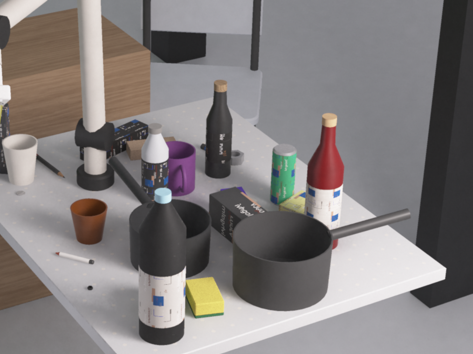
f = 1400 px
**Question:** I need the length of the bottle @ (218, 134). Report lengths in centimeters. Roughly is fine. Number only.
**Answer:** 24

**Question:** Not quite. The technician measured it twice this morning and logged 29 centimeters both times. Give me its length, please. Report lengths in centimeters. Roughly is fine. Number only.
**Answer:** 29

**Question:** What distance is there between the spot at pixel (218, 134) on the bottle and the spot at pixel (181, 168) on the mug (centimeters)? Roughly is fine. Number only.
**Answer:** 16

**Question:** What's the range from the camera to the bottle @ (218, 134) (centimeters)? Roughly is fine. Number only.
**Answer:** 388

